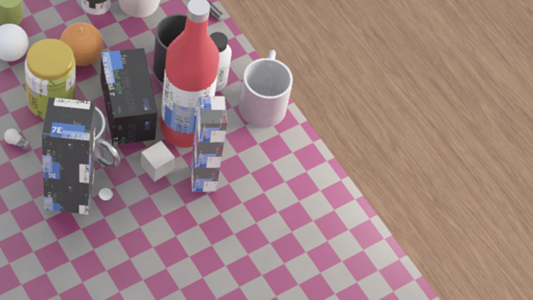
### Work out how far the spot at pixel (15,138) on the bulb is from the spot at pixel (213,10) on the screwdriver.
approx. 0.4 metres

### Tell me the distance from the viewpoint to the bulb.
approx. 2.06 metres

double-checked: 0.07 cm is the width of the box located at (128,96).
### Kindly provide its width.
I think there's been a mix-up: it looks like 0.07 metres, not 0.07 cm.

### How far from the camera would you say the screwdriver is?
approx. 2.25 metres

